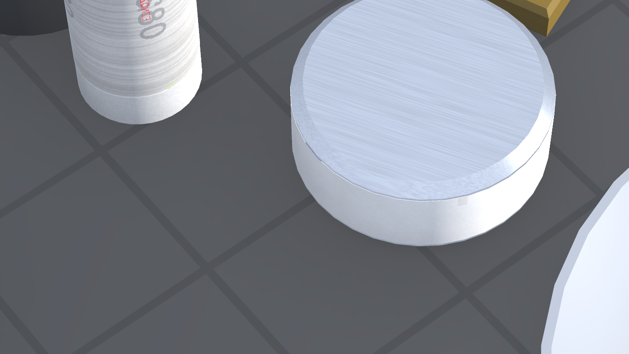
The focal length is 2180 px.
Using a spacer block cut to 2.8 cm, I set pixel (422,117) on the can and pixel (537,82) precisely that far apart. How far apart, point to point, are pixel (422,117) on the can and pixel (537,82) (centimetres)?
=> 2.8 cm
